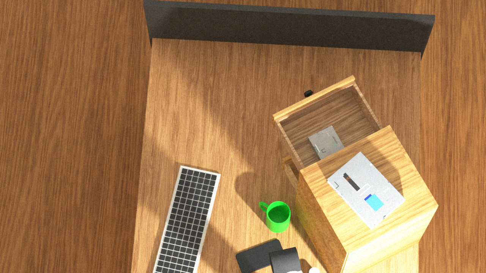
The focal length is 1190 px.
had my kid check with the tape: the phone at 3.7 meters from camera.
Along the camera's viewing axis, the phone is 3.7 meters out.
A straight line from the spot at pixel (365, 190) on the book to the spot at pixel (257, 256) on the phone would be 0.5 meters long.
